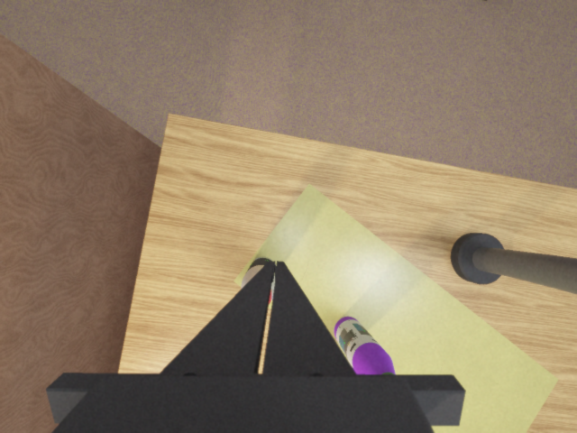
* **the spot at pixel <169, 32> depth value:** 127.9 cm
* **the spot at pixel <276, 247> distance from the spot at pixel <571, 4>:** 252.9 cm
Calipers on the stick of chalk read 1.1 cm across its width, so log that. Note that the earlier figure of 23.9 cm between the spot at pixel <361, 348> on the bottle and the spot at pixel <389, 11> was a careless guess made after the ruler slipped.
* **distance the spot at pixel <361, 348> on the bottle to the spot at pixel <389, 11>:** 183.4 cm
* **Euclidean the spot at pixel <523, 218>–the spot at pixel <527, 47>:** 178.8 cm
